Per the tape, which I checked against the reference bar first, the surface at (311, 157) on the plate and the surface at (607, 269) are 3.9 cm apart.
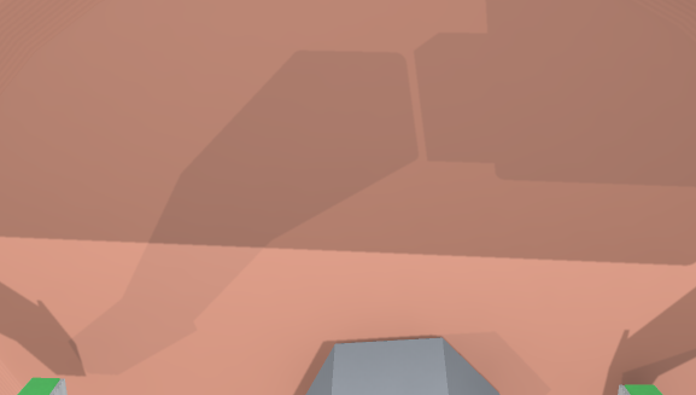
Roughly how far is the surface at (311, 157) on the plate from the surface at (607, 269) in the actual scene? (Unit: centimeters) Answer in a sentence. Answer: The distance from the surface at (311, 157) on the plate to the surface at (607, 269) is 3.9 cm.
